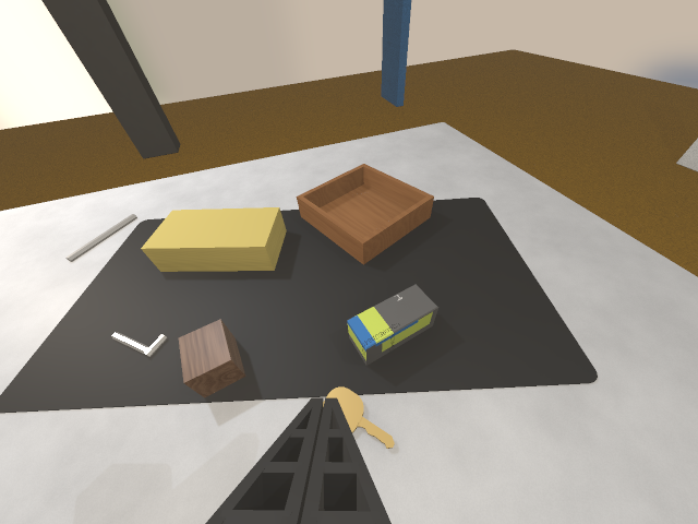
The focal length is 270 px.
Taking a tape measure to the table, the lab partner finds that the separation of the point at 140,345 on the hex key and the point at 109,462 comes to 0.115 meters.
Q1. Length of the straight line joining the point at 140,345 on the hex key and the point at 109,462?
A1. 0.115 meters.

